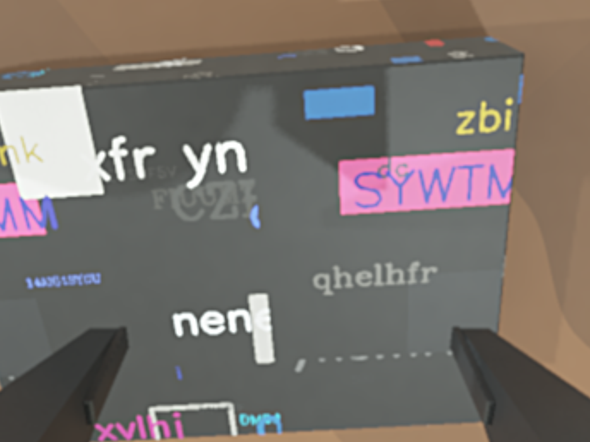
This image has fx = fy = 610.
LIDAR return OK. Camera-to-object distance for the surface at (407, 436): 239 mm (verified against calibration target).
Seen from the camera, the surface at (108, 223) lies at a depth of 166 mm.
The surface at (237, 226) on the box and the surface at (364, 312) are 46 mm apart.
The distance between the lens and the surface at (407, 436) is 239 mm.
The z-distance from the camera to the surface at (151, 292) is 175 mm.
